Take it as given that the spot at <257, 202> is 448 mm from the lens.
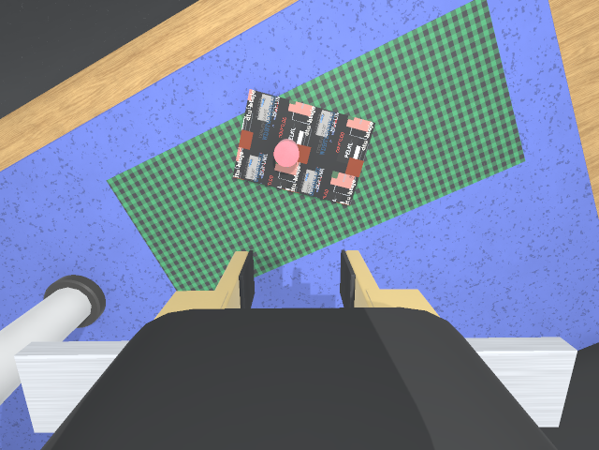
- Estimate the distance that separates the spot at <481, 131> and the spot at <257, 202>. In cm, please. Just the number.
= 30.8
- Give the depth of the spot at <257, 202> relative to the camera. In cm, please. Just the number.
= 44.8
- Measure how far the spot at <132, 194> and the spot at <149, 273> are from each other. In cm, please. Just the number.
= 11.7
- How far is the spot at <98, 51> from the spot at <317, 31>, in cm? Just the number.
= 82.2
